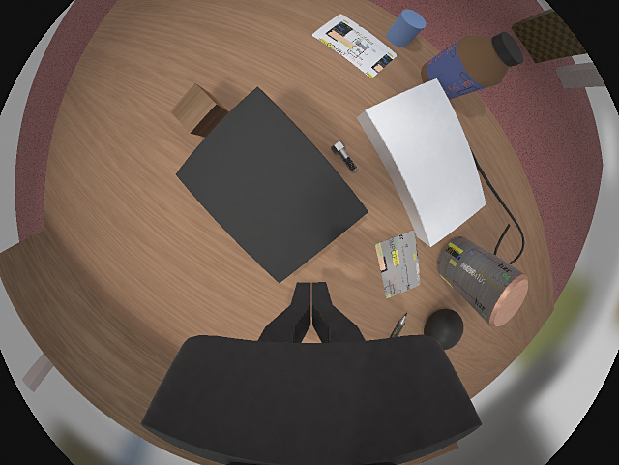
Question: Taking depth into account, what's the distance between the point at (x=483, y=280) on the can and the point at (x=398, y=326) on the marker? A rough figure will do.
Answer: About 15 cm

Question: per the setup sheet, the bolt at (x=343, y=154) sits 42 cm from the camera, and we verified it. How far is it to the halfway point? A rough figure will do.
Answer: 21 cm

